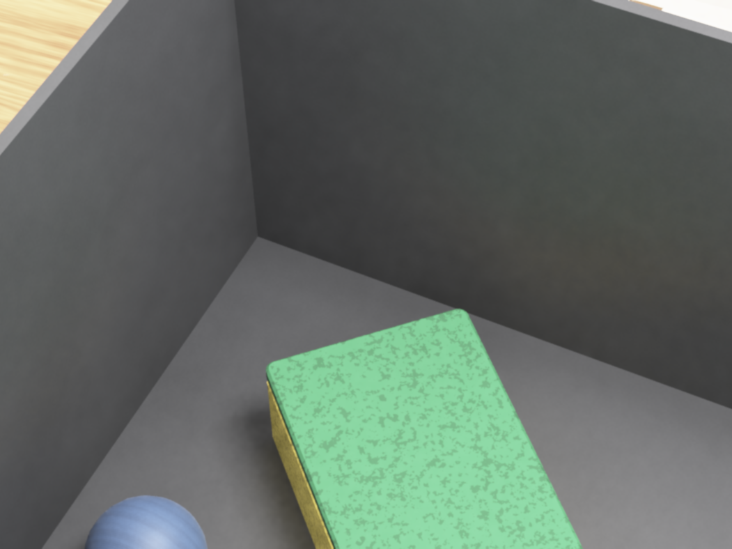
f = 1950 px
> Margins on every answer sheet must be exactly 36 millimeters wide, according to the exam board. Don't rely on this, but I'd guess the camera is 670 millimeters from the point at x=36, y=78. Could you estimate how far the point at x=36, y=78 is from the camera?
802 millimeters
